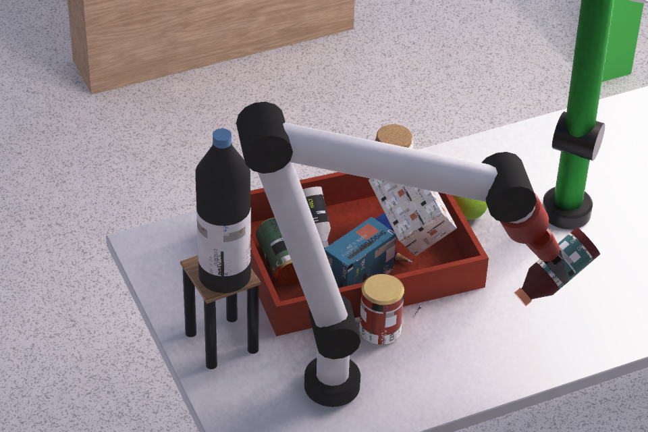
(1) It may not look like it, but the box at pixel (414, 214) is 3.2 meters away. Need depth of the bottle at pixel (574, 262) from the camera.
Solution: 2.9 meters
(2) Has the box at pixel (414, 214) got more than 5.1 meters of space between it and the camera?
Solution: No
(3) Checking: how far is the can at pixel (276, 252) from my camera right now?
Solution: 3.2 meters
